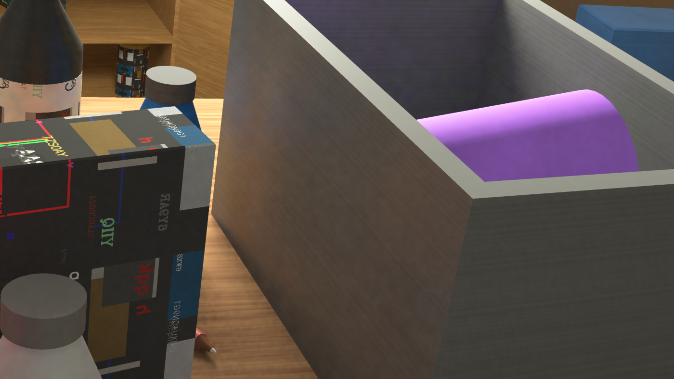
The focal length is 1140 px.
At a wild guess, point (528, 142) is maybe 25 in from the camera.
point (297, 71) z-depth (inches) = 25.1
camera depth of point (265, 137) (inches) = 27.1
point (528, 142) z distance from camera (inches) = 22.5
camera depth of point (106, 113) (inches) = 18.5
